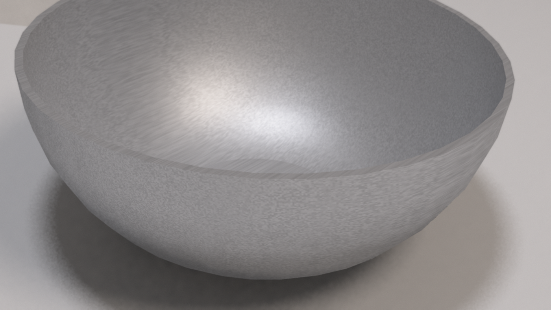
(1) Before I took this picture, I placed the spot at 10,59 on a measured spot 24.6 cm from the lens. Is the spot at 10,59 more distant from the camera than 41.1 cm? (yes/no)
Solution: No
